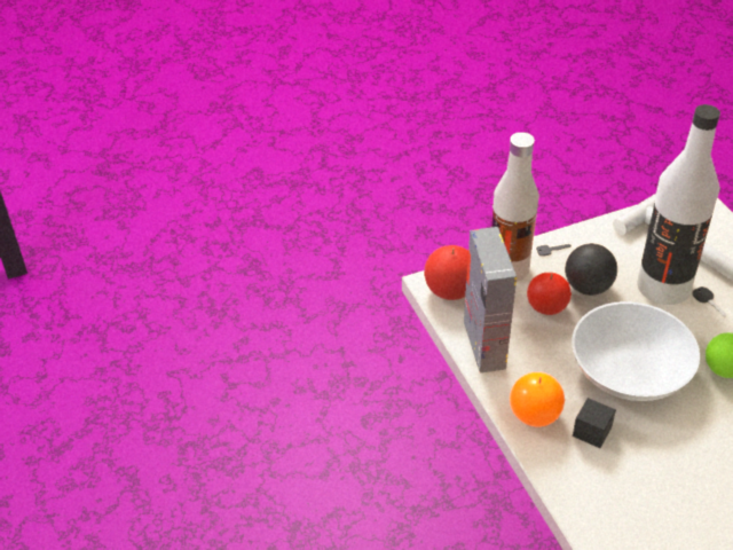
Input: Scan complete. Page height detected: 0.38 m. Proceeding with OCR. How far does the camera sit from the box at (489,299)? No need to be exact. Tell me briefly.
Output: Close to 1.3 m.
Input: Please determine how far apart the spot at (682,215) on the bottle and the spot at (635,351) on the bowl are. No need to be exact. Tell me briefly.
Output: It's about 0.2 m.
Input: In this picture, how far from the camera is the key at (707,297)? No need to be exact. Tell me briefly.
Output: The camera is 1.5 m from the key at (707,297).
